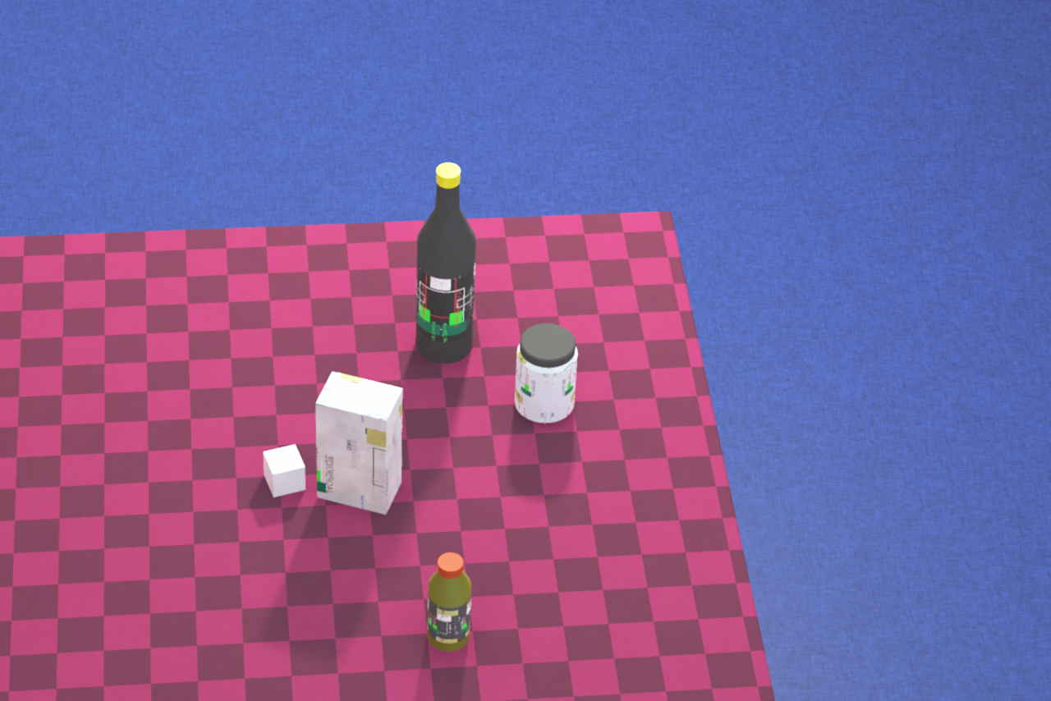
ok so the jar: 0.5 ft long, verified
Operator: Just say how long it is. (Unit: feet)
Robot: 0.5 ft end to end.
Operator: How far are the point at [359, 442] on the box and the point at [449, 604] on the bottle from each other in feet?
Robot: I get 1 ft.
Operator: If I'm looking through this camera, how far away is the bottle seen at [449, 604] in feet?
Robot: It's 13.2 ft away.
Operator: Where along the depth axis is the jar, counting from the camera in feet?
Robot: The depth is 14.3 ft.
